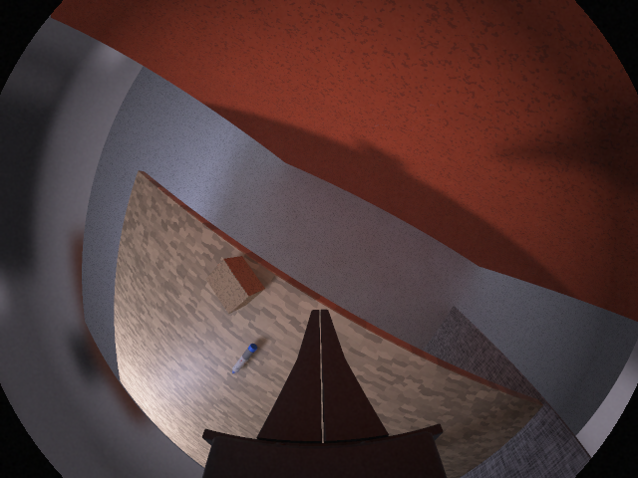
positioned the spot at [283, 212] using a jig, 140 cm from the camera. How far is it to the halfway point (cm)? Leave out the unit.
70
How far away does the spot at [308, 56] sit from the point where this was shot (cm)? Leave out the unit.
19.5
